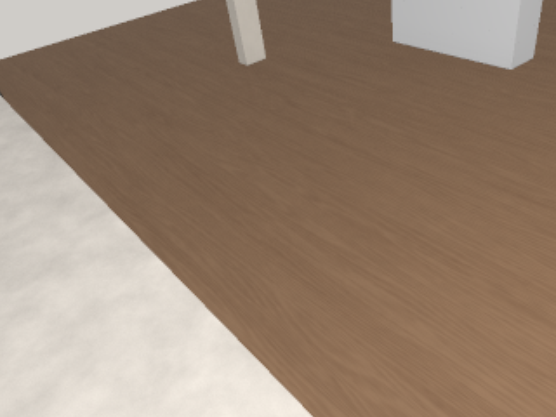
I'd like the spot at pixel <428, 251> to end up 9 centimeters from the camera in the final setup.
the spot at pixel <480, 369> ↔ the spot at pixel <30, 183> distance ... 101 centimeters
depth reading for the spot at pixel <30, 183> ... 71 centimeters
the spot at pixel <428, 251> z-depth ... 152 centimeters
